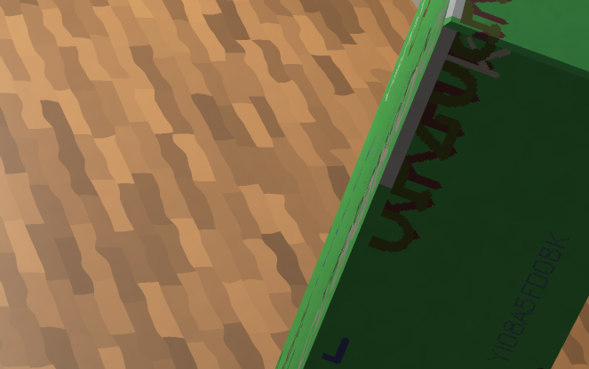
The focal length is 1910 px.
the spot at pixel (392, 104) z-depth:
347 mm
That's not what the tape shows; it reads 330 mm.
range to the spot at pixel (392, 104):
330 mm
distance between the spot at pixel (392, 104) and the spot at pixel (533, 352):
54 mm
